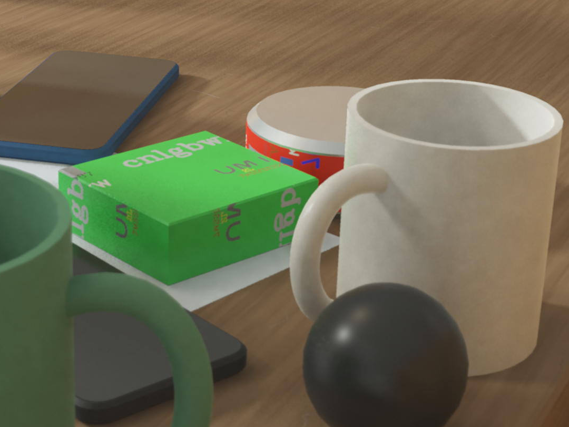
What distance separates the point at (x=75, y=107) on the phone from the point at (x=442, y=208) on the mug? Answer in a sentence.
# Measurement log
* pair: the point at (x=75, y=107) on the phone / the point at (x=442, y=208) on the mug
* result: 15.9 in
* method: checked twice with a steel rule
Measured in 3D, the distance from the point at (x=75, y=107) on the phone to the point at (x=442, y=208) on the mug is 15.9 in.
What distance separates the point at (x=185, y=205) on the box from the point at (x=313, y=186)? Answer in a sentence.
Between the point at (x=185, y=205) on the box and the point at (x=313, y=186), the distance is 3.3 in.
